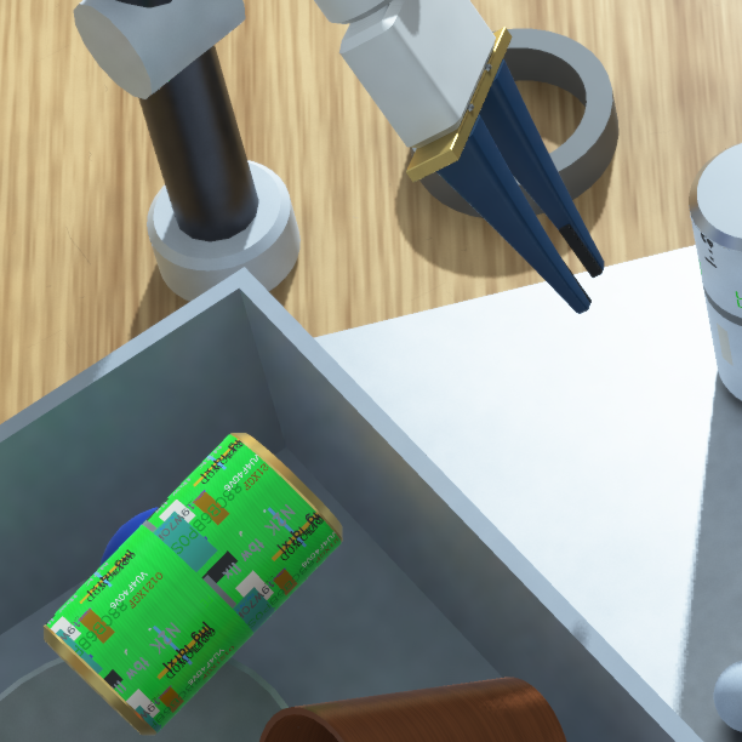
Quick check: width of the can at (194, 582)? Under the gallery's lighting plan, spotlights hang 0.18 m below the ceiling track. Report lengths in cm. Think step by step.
Depth ~ 197.4 cm
Opposite edges: (138, 527), (250, 636)
Apparent span = sqrt((250 - 138)**2 + (636 - 527)**2) = 156 px
Focal length ~ 4700 px
Real span = depth * apparent span / focal length = 197.4 * 156 / 4700 = 6.6 cm
